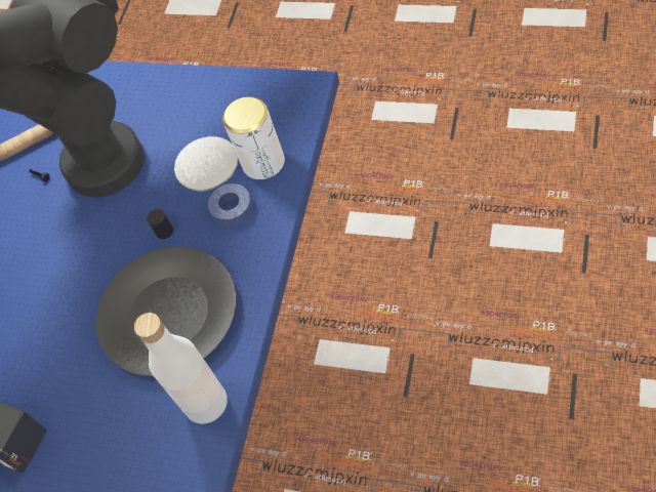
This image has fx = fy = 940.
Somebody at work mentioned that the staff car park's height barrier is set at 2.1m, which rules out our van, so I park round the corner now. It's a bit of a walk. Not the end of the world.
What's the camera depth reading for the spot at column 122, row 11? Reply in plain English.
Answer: The depth of the spot at column 122, row 11 is 2.93m.
